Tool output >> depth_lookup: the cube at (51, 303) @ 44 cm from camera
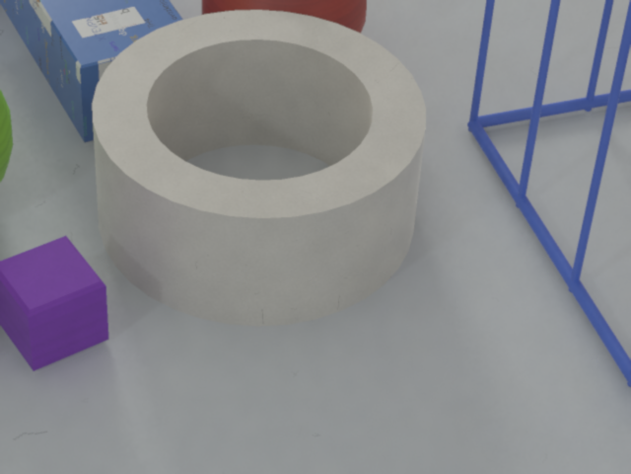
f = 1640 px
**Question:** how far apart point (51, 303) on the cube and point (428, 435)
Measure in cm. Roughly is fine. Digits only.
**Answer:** 11

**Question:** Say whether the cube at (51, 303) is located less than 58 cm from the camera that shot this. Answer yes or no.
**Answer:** yes

